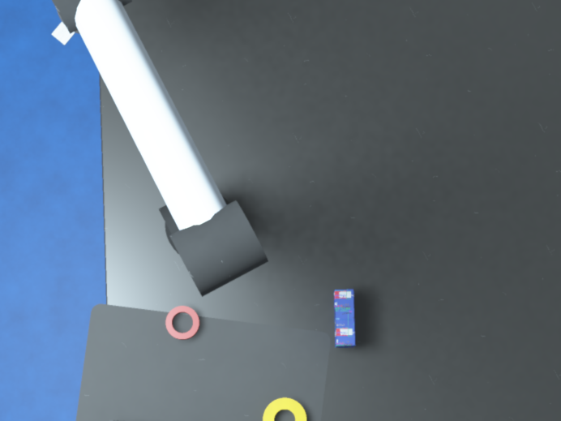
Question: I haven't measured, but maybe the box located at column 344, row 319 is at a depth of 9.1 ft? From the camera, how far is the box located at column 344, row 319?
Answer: Roughly 8.7 ft

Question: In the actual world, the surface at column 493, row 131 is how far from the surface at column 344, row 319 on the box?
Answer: Roughly 1.2 ft

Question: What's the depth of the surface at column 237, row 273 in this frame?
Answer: Roughly 7 ft

